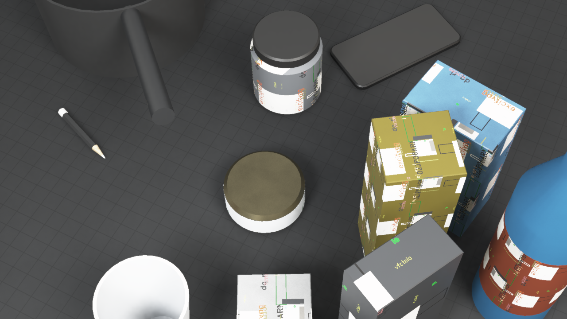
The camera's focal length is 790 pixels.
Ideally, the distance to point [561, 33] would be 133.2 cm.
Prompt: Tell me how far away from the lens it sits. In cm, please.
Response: 96

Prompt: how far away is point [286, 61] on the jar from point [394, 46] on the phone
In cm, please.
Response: 18.1

